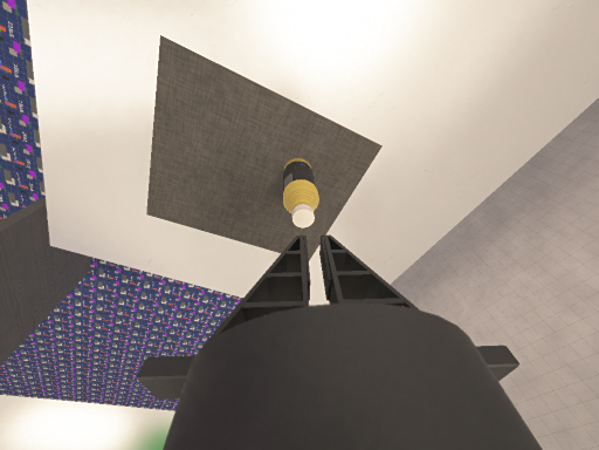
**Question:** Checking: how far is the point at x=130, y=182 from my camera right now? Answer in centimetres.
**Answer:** roughly 42.5 centimetres

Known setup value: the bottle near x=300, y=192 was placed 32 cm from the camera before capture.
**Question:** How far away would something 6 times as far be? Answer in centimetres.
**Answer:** 192 centimetres

